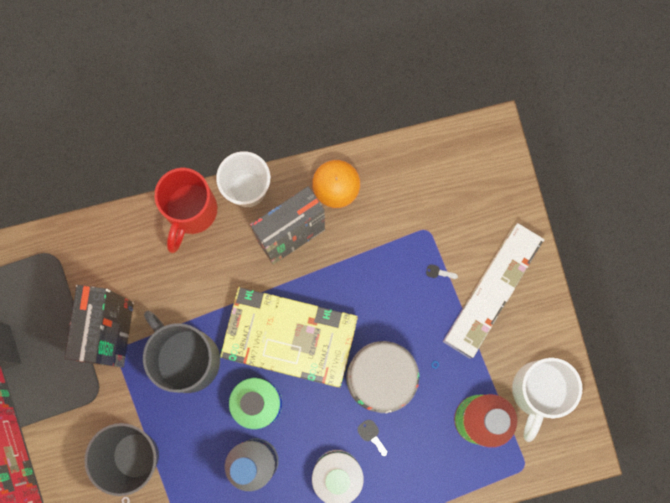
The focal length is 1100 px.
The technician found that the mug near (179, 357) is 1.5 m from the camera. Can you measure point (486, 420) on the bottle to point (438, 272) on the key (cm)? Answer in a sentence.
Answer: It comes to 27 centimeters.
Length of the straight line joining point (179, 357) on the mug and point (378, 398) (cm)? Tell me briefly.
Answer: 31 centimeters
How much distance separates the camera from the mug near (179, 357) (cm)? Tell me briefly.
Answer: 150 centimeters.
